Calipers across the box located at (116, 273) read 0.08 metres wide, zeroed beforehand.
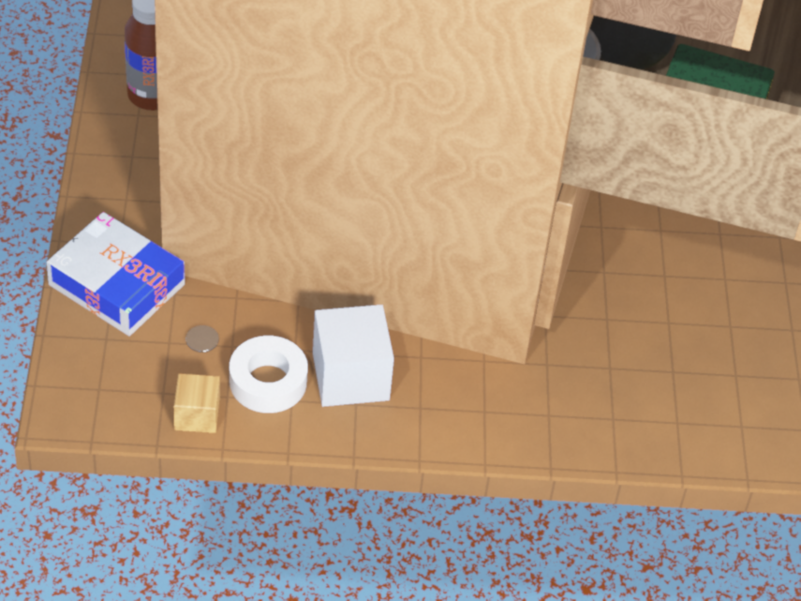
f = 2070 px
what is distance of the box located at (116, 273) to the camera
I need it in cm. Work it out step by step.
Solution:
True size = 8.0 cm, as given
Edges: (68, 242), (164, 303)
Apparent size = sqrt((164 - 68)^2 + (303 - 242)^2) = 114 px
Distance = focal length * true size / apparent size = 2070 * 8.0 / 114 = 145.3 cm
